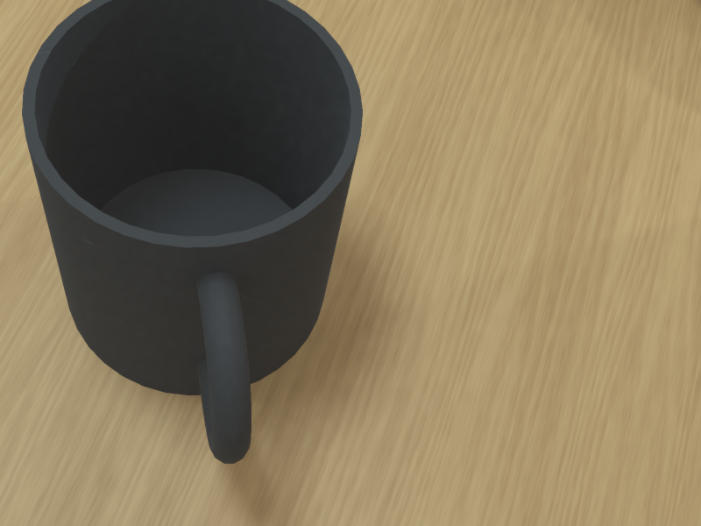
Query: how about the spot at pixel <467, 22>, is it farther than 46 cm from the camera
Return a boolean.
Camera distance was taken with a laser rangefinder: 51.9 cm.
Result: True
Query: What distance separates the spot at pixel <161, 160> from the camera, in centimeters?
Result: Approx. 44 cm.
